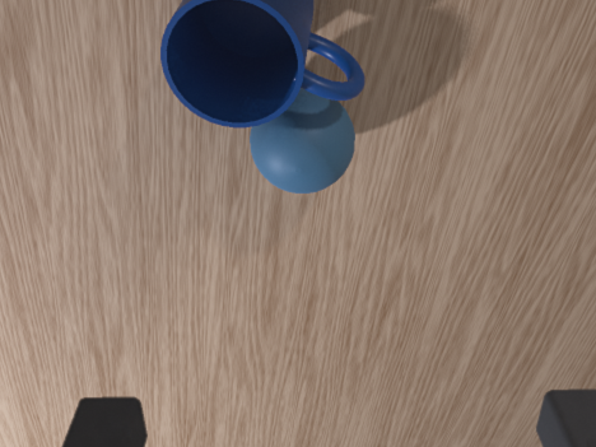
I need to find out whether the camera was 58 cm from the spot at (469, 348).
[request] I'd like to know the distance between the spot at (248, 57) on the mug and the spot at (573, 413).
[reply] About 34.1 cm
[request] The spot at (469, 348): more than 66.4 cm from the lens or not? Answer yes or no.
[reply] No
